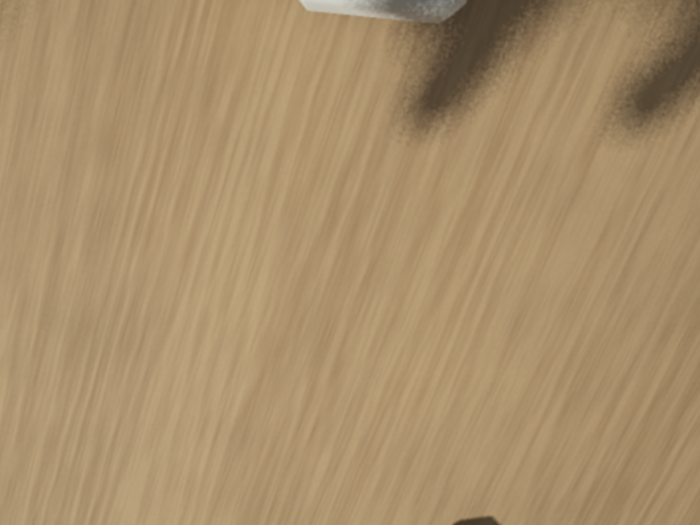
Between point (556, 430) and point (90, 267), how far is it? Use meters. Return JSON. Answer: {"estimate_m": 0.131}
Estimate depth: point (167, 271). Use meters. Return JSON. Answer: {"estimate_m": 0.163}
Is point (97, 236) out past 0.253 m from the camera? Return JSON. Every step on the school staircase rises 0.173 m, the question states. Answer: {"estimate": false}
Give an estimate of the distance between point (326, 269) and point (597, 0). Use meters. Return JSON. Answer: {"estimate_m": 0.088}
